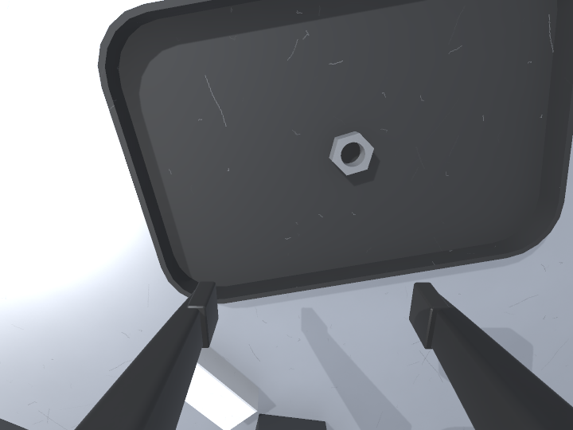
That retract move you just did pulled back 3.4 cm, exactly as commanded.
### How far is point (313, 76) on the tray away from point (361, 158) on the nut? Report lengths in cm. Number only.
4.8

